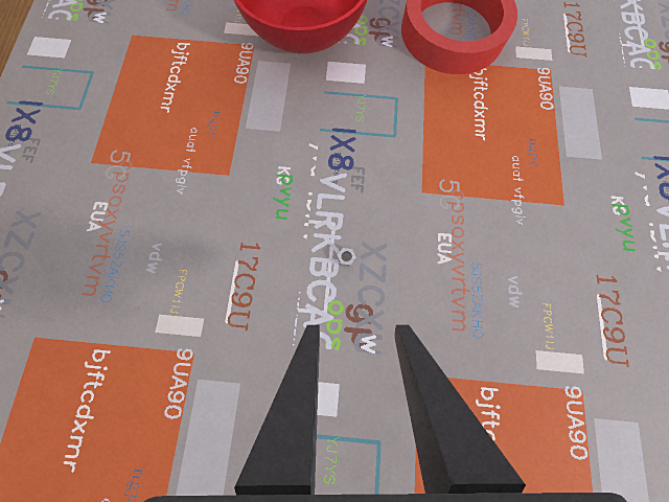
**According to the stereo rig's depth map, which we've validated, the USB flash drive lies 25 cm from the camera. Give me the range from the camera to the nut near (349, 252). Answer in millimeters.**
255mm.

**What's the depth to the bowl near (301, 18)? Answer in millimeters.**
317mm.

